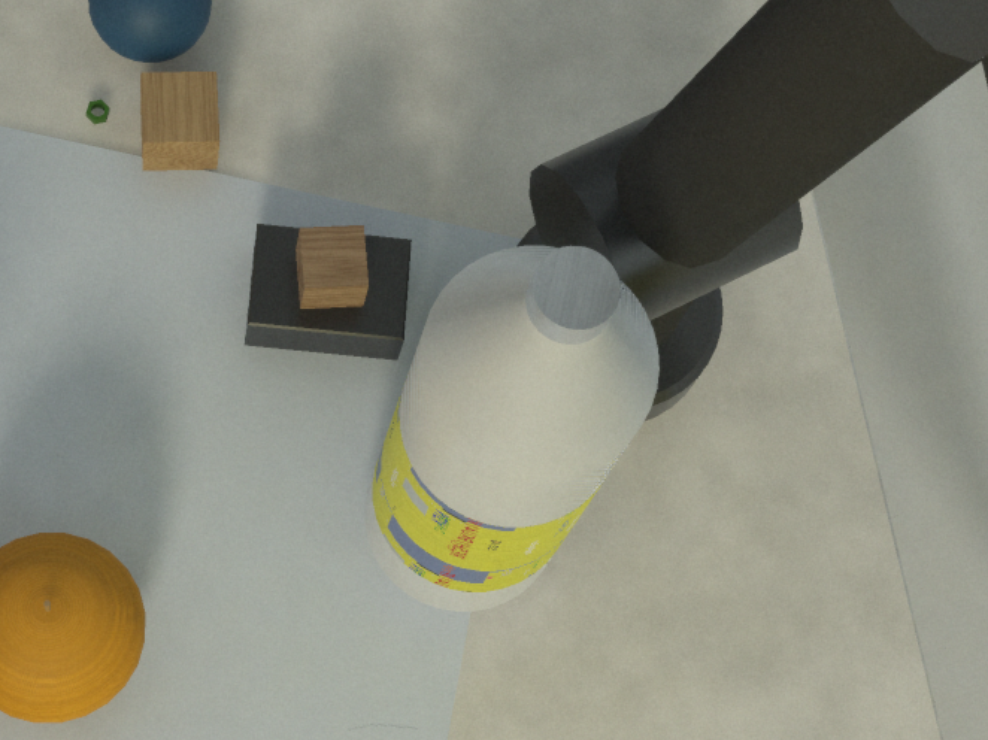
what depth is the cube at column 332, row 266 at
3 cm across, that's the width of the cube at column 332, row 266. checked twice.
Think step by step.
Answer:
Physical size = 3.0 cm (as stated)
Edges: (298, 268), (366, 265)
Size in pixels = √((366 - 298)² + (268 - 265)²) = 68 px
Focal length ≈ 2550 px
Depth = focal length · physical size / size in pixels = 2550 · 3.0 / 68 = 112.5 cm
